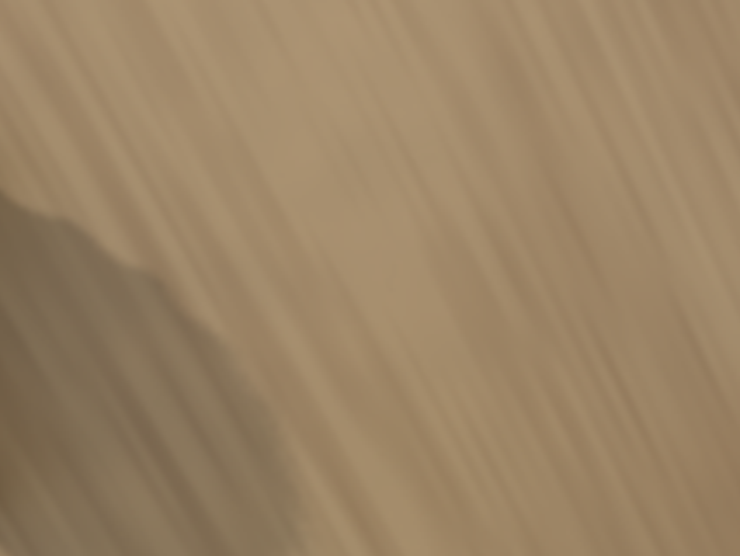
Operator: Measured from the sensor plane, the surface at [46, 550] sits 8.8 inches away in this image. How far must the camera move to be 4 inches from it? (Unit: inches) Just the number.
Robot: 4.8
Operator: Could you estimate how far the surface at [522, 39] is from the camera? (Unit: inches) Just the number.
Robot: 8.4
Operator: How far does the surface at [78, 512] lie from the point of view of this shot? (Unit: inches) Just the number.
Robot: 8.8
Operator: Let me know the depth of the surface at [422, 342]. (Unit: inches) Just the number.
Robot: 8.6
